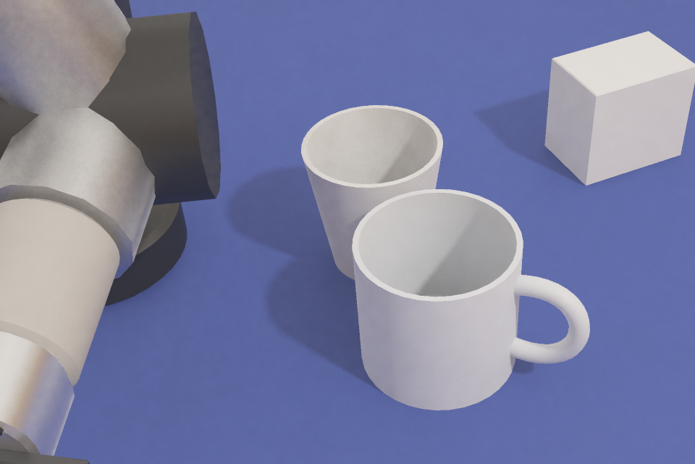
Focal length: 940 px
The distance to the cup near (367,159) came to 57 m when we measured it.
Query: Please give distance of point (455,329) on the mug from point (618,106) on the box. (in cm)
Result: 22 cm
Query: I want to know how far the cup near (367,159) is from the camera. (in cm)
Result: It looks closer to 57 cm, so I'd double-check that 57 m.
